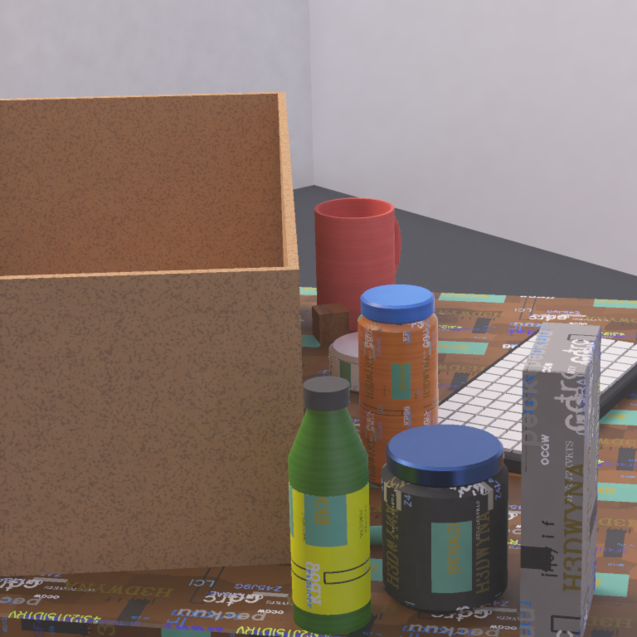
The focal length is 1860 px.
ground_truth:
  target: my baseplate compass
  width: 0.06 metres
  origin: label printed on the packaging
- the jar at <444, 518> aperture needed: 0.09 metres
